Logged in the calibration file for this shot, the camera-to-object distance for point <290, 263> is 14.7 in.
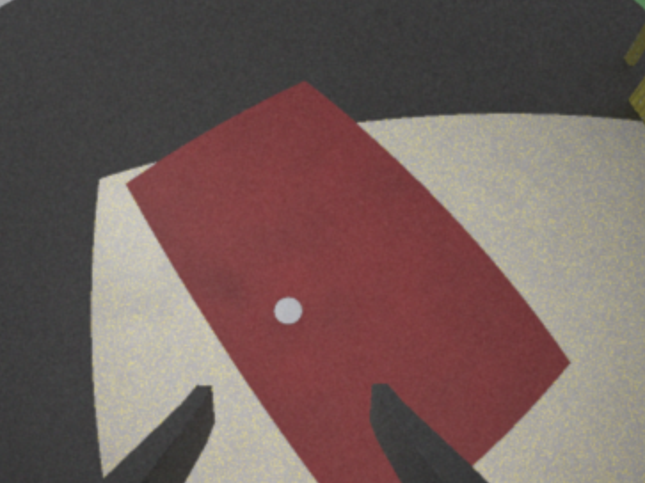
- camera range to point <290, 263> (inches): 14.7
